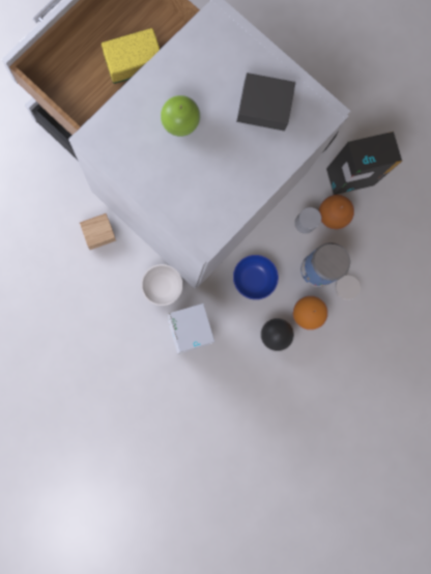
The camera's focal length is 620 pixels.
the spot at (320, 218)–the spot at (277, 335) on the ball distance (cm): 25.8
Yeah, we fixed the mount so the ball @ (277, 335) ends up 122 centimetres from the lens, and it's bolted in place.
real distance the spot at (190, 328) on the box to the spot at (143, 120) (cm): 35.9
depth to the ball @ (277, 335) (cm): 122
